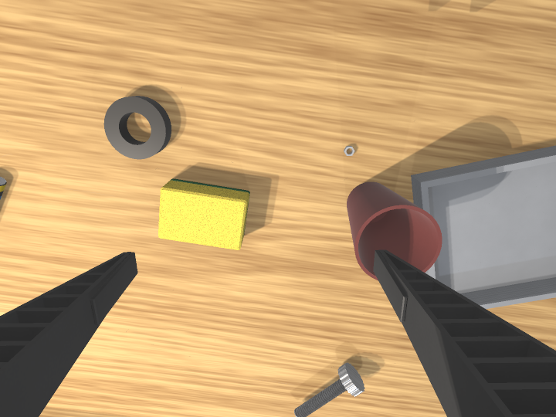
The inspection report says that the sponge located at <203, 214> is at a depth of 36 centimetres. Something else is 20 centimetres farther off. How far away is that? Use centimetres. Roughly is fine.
56 centimetres
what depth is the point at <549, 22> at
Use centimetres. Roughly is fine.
33 centimetres
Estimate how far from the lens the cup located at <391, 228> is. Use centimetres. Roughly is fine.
37 centimetres
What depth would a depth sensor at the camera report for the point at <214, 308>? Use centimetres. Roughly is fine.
44 centimetres
